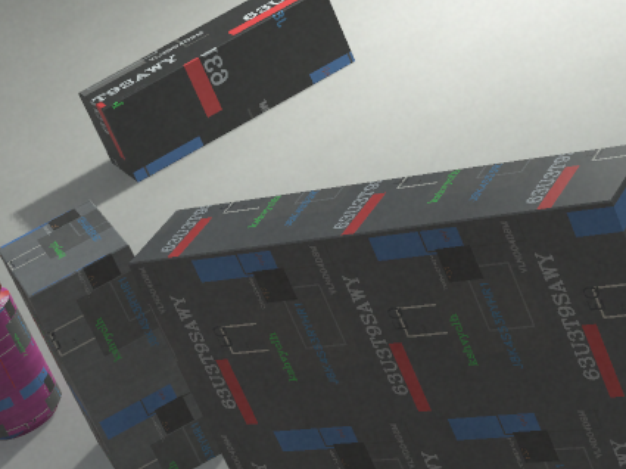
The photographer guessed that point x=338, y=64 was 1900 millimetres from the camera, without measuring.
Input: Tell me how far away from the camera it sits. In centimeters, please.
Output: 188.3
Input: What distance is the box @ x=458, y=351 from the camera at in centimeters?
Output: 112.8
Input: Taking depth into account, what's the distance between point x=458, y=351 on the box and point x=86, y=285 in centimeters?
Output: 28.4
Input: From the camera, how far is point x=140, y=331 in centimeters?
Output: 134.1
